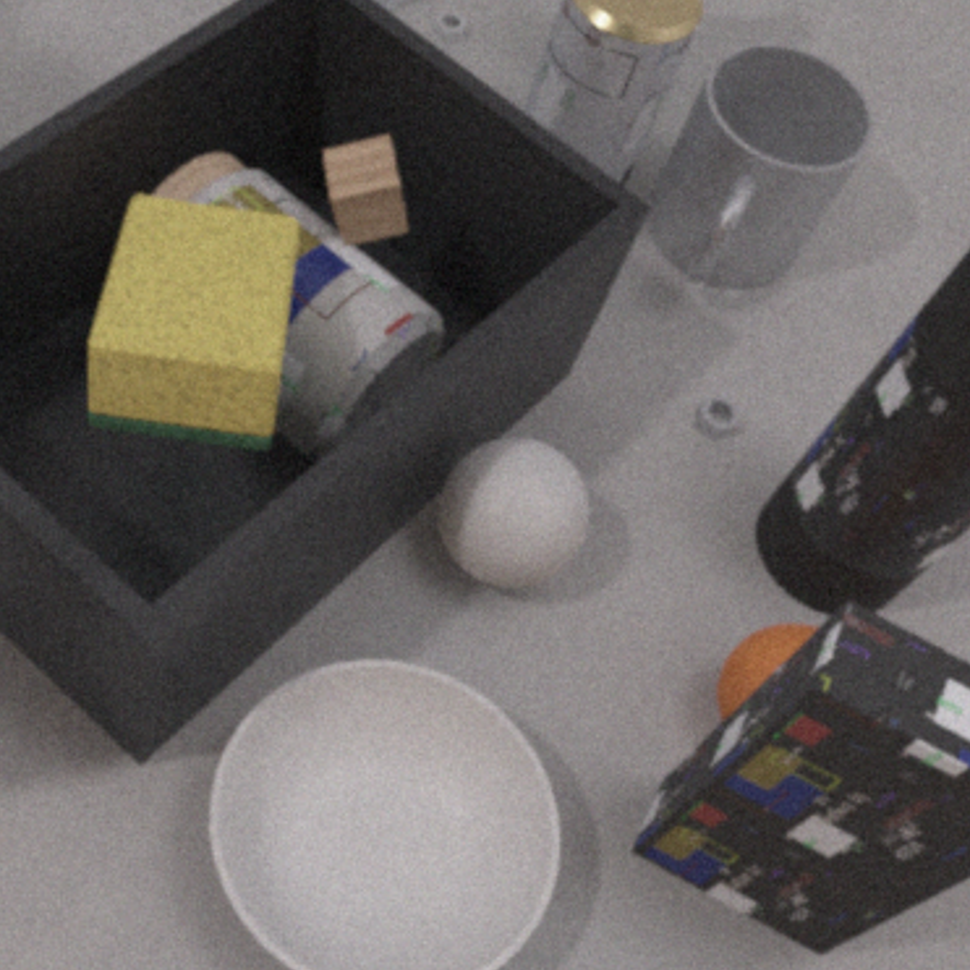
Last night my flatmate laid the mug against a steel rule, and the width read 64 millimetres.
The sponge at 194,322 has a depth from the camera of 394 millimetres.
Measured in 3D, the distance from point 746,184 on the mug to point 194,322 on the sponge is 245 millimetres.
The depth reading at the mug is 522 millimetres.
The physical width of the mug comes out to 64 millimetres.
